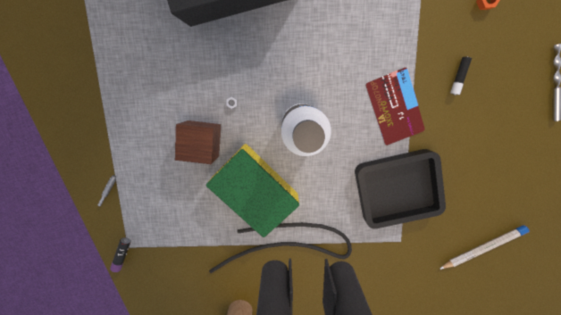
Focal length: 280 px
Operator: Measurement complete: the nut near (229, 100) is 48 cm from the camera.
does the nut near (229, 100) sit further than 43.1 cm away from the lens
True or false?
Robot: True
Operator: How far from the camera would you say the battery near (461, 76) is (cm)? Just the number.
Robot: 46.4
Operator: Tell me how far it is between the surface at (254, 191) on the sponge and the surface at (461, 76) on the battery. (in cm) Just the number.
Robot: 39.6
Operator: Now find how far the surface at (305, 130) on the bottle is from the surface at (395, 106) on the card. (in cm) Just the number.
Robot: 22.3
